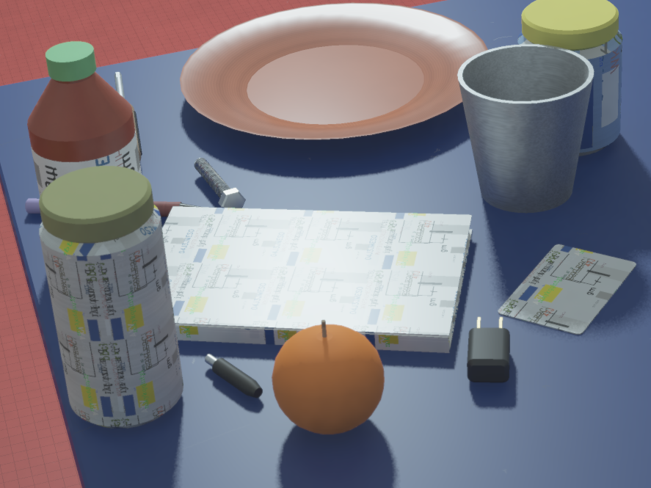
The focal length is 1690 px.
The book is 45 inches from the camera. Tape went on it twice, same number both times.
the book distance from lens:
45 inches
